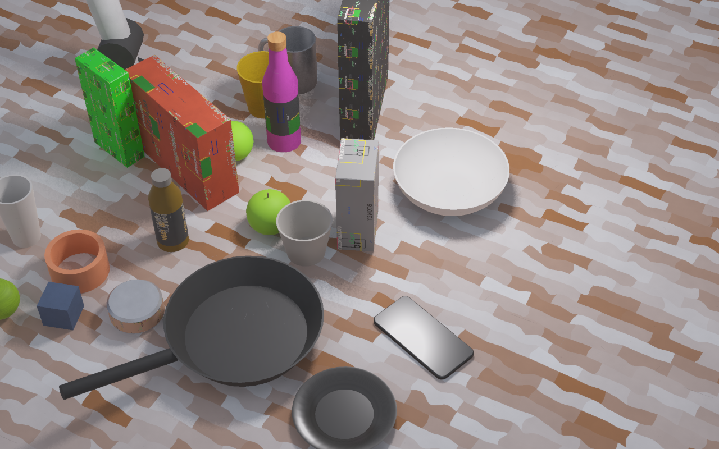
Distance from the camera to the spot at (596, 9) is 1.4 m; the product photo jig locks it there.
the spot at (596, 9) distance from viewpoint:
1.4 m
